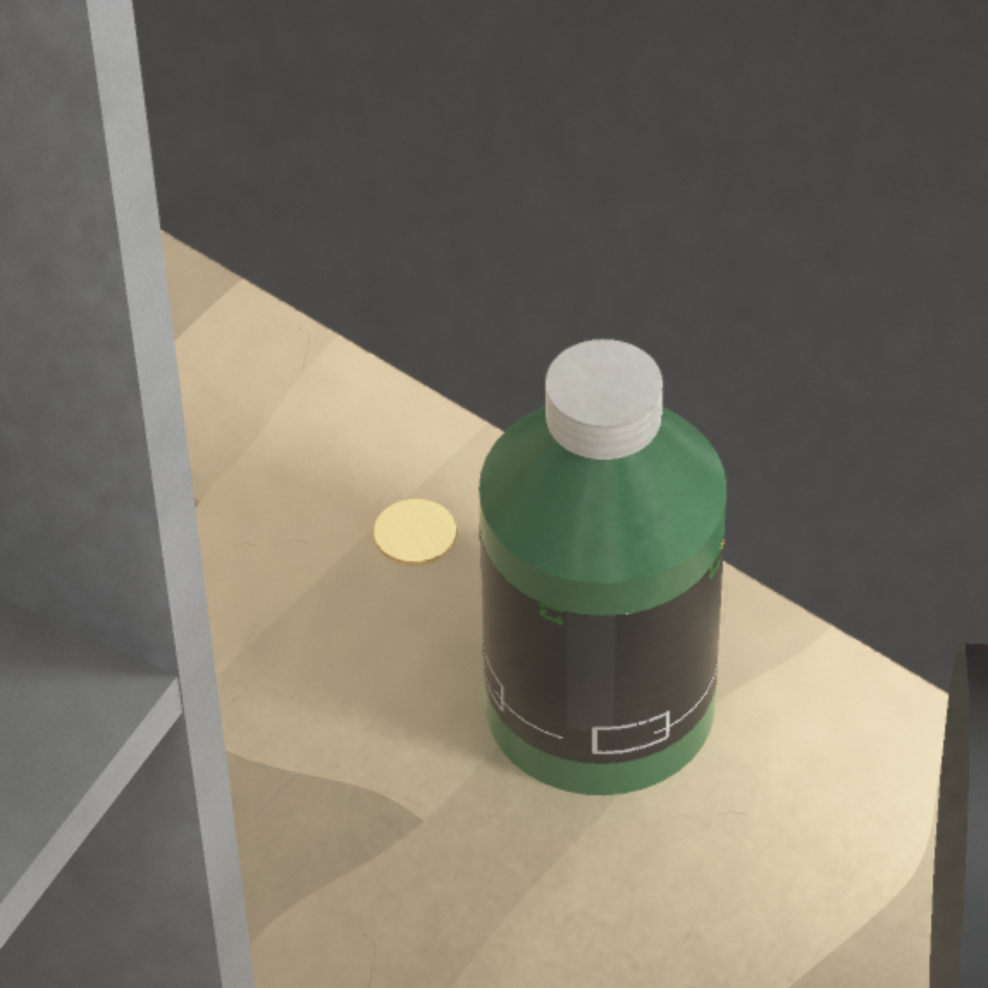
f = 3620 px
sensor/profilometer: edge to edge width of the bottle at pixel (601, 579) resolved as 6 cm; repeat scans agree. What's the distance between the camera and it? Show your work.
Actual span ≈ 6.0 cm, as given
Endpoints: (481, 567), (722, 567)
Span in the image = 722 − 481 = 241 px
Distance = focal length × actual span / span in the image = 3620 × 6.0 / 241 = 90.1 cm
